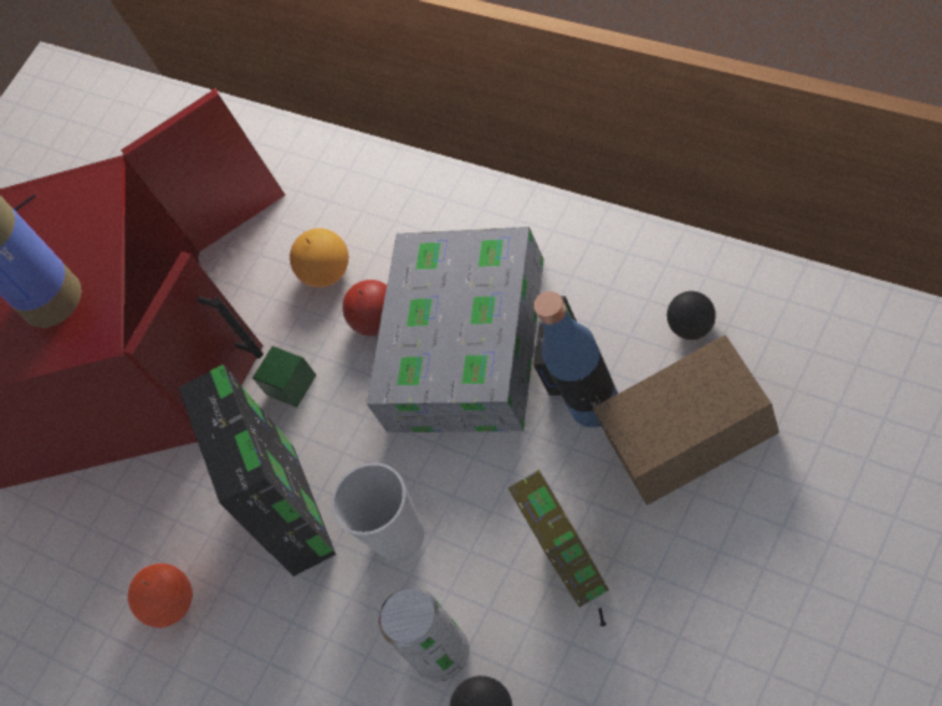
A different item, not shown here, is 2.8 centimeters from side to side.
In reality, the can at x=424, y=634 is 6 centimeters wide.
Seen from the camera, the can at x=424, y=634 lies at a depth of 164 centimeters.
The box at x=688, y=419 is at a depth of 173 centimeters.
